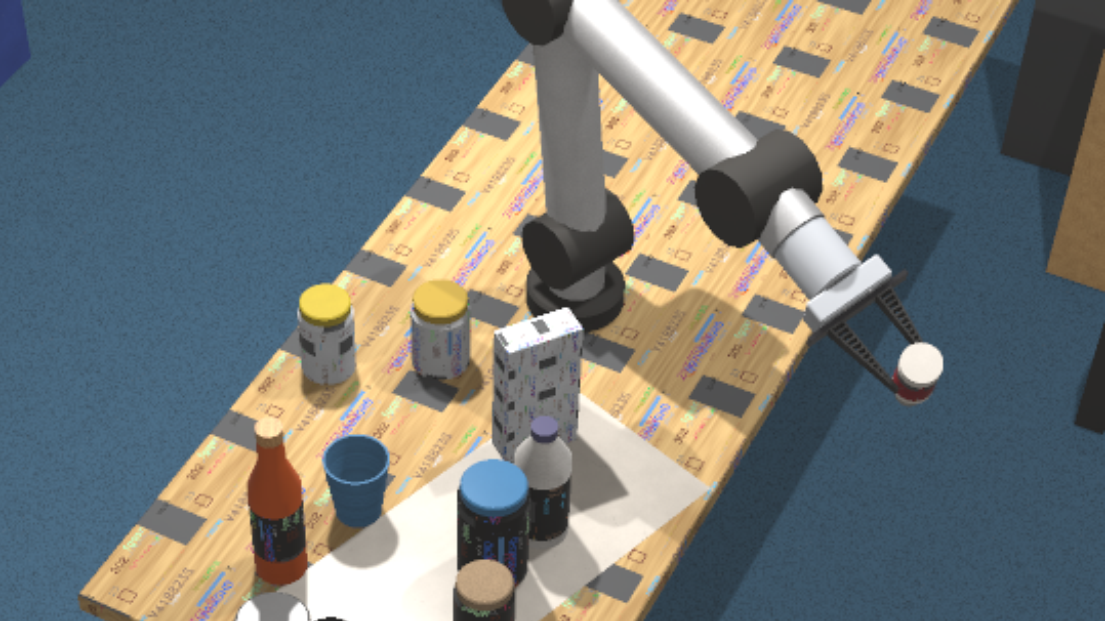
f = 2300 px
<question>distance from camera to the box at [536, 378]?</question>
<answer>2.63 m</answer>
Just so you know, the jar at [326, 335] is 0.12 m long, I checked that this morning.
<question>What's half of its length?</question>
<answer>0.06 m</answer>
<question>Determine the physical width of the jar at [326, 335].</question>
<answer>0.06 m</answer>
